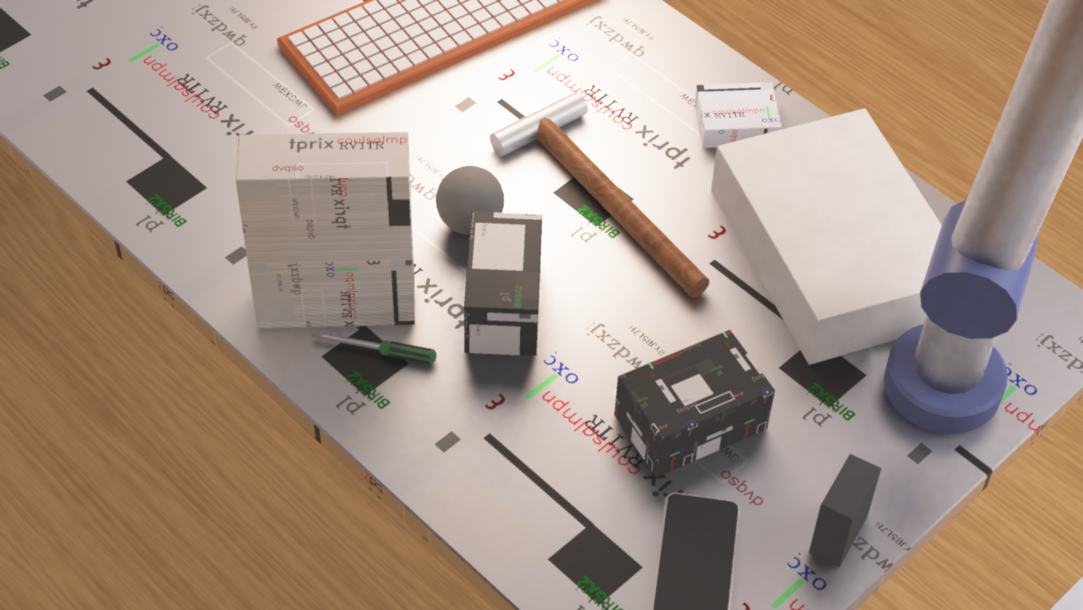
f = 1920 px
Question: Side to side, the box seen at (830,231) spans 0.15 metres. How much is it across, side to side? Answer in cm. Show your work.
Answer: Actual size ≈ 15.0 cm (your figure)
There's nothing to calculate: the width is 15.0 cm.
